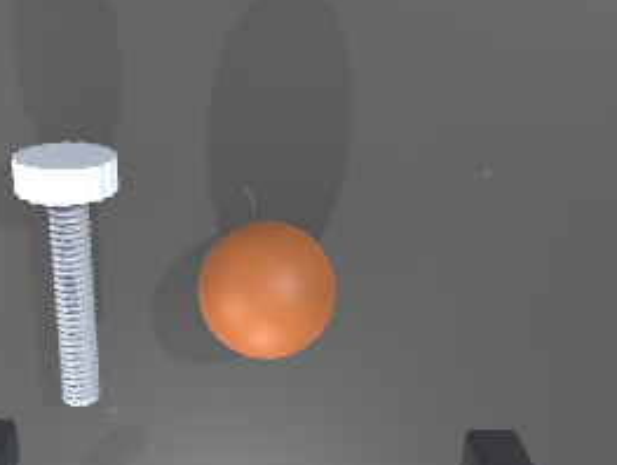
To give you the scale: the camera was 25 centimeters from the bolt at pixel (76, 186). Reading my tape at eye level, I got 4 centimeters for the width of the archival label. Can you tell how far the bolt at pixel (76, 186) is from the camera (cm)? 25 centimeters.
